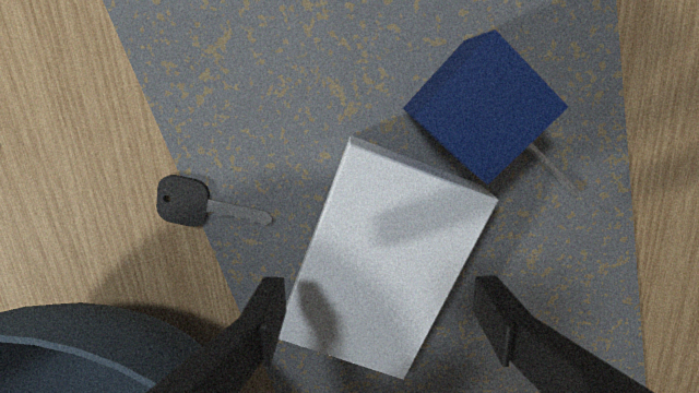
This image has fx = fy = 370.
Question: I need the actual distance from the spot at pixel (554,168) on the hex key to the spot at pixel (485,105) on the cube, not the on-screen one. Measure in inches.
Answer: 2.6

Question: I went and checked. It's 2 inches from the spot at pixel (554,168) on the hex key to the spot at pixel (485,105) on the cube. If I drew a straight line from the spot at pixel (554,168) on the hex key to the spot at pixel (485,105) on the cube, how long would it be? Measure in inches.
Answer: 2

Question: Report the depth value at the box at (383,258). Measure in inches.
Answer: 5.1

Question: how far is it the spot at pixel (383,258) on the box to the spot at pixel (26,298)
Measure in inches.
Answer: 6.1

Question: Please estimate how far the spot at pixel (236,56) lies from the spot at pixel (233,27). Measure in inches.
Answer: 0.4

